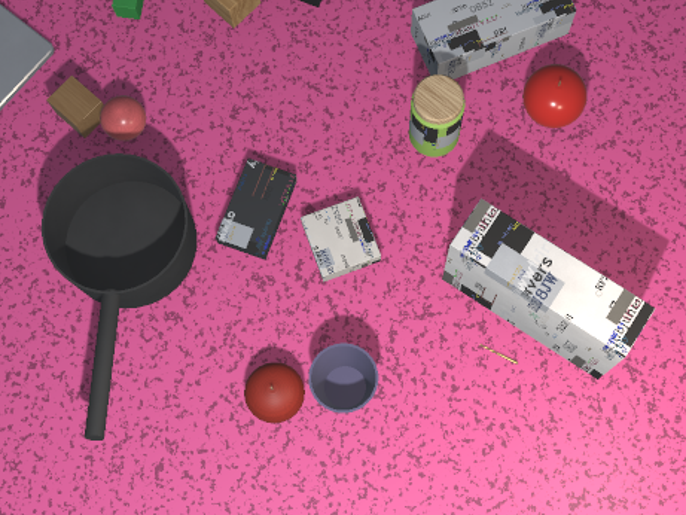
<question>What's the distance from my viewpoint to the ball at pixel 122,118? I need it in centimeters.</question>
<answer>149 centimetres</answer>
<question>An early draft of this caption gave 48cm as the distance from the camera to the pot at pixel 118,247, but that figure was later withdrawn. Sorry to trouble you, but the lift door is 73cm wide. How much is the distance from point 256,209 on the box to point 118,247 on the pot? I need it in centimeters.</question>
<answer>18 centimetres</answer>
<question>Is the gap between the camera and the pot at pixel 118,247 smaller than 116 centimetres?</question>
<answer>Nope</answer>
